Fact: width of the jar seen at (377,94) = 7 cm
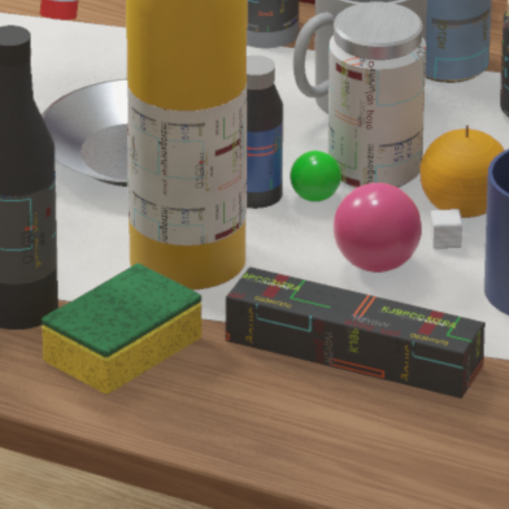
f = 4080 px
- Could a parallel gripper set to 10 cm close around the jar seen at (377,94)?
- yes
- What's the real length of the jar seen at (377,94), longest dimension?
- approximately 13 cm
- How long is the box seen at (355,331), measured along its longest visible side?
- approximately 19 cm
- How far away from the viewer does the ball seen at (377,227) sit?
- approximately 291 cm
